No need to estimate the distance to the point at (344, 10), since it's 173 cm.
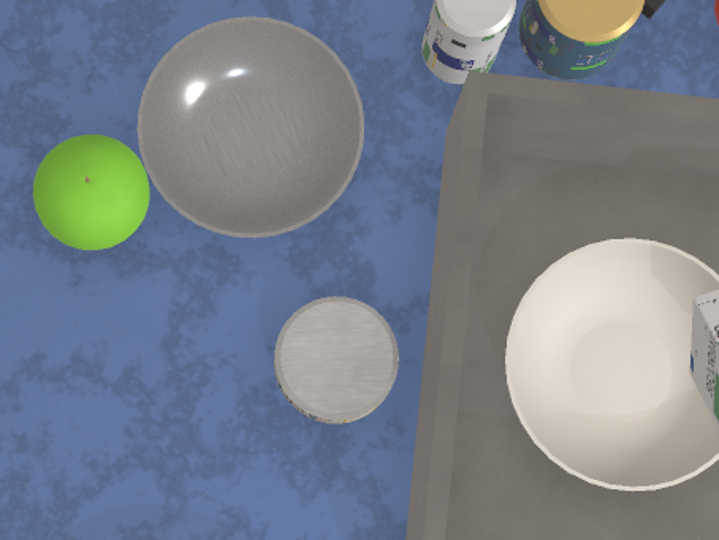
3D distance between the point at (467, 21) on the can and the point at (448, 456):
31 cm.
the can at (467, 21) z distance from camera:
159 cm.
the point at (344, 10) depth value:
173 cm.
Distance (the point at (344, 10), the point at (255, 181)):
15 cm.
